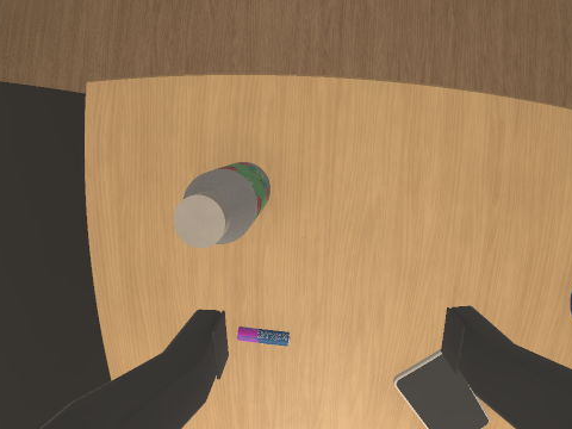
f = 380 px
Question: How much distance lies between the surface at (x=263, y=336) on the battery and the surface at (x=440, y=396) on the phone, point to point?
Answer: 207 mm

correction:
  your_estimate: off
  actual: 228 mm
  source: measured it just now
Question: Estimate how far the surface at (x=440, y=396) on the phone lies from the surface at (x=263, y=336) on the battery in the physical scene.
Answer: 228 mm

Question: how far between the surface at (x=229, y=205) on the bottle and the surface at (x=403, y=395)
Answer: 321 mm

